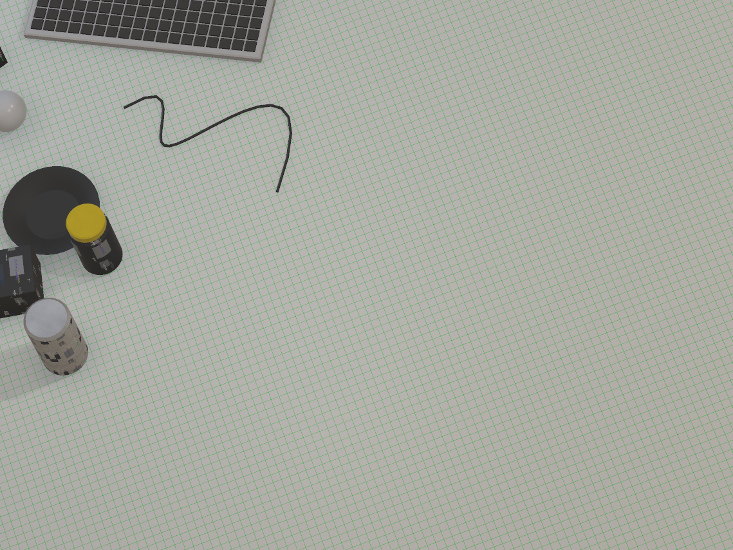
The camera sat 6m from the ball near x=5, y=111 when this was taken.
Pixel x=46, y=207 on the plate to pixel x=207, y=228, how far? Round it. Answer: Roughly 0.3m
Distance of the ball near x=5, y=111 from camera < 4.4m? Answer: No
